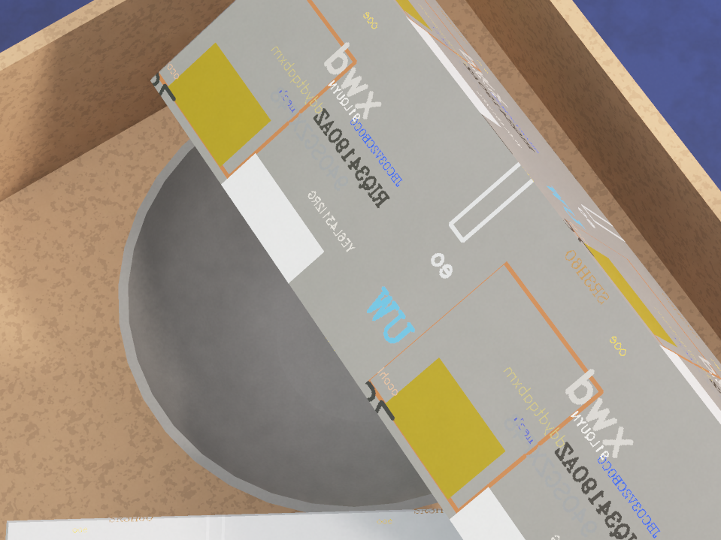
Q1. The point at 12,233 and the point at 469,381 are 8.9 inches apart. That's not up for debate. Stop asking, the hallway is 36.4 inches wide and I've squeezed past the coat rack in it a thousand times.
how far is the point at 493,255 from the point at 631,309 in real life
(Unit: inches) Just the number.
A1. 1.6

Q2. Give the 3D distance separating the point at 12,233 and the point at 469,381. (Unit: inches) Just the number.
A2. 8.9

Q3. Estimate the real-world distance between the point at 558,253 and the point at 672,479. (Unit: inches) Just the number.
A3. 2.5

